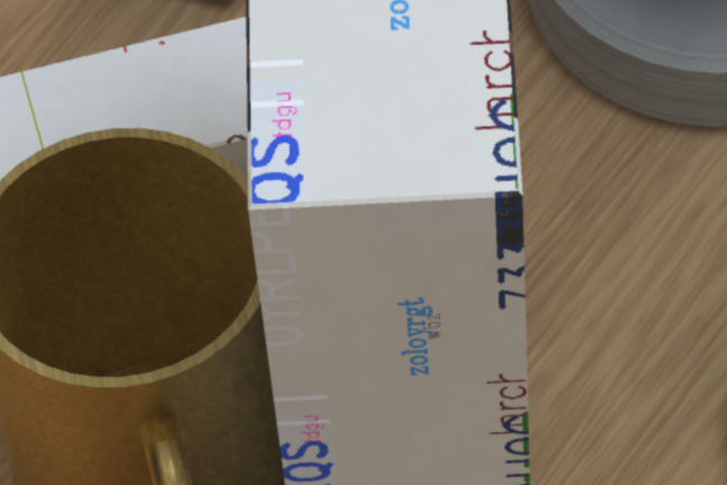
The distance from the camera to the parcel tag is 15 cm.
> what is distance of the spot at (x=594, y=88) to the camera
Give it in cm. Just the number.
110.8
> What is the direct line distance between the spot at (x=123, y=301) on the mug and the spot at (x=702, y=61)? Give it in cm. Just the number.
18.4
